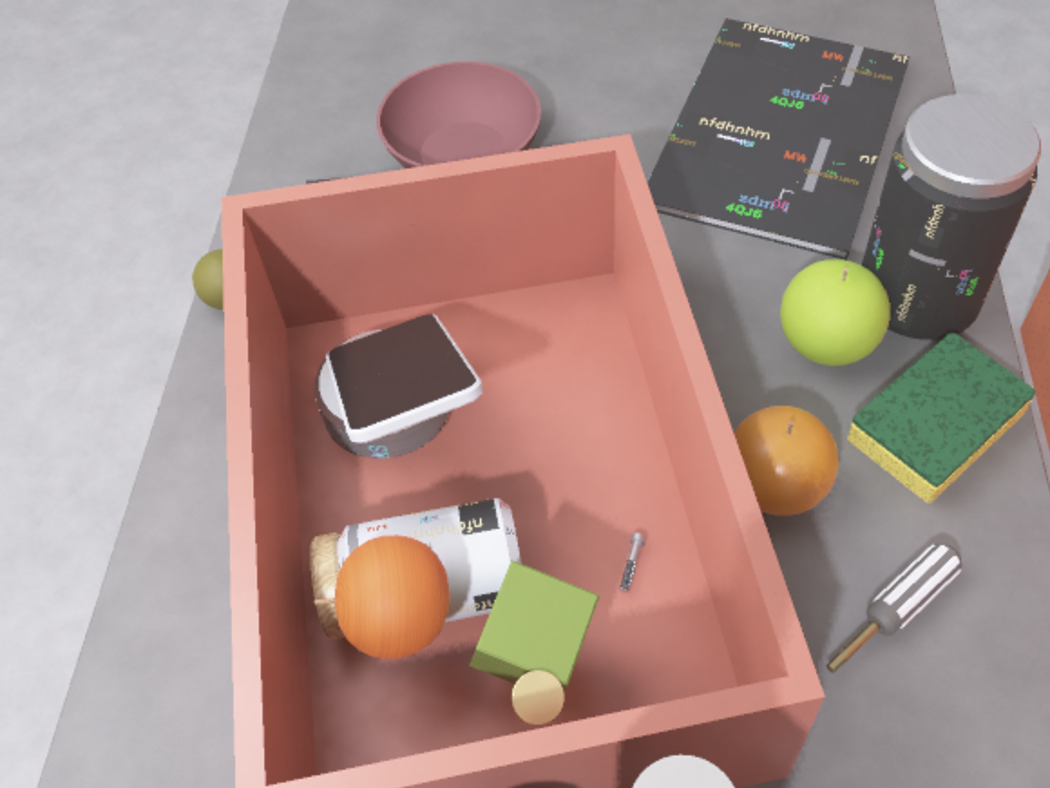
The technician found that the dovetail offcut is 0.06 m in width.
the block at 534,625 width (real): 0.05 m.
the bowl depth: 0.9 m.
